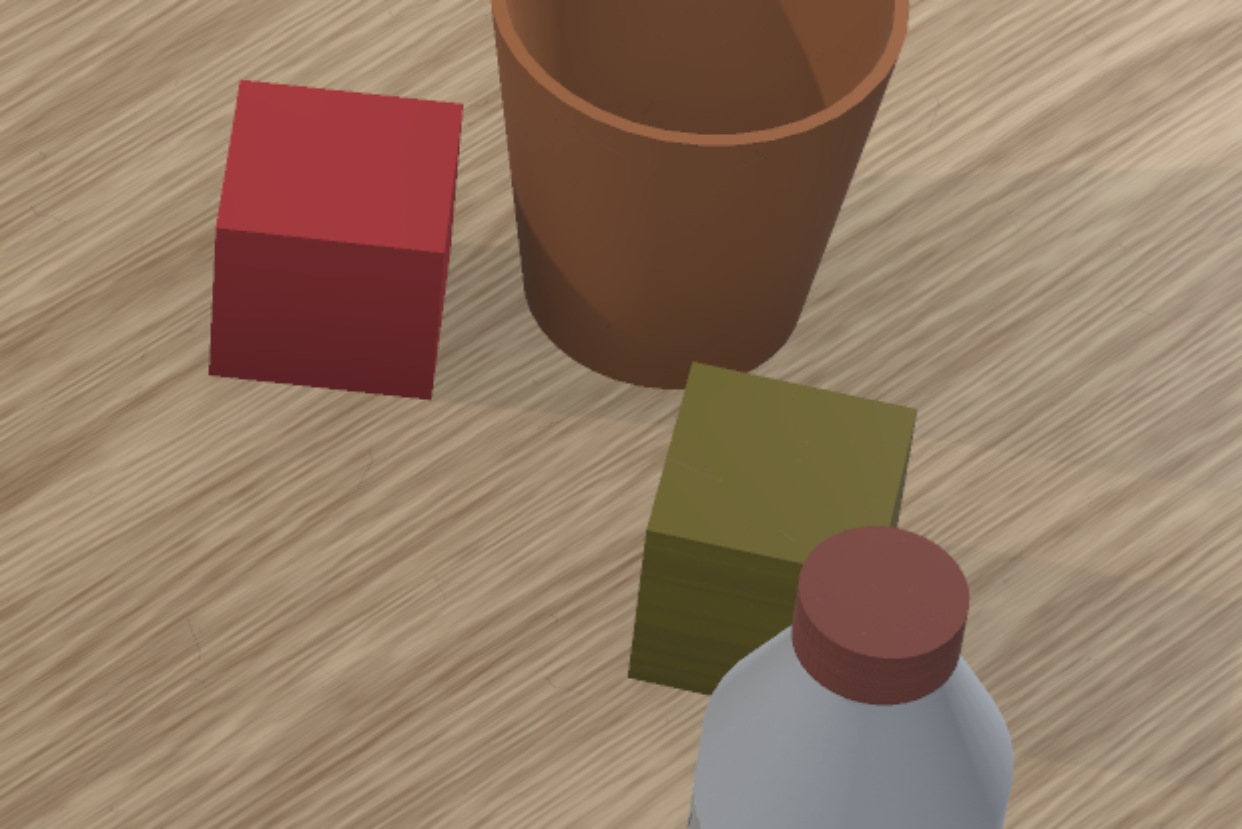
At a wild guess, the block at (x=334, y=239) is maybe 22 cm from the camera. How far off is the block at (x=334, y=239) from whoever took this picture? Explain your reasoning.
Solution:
True span ~ 4.8 cm
Opposite edges: (218, 226), (451, 252)
Span in pixels = sqrt((451 - 218)**2 + (252 - 226)**2) = 234 px
Focal length ~ 6320 px
Depth = focal length * true span / span in pixels = 6320 * 4.8 / 234 = 129.6 cm
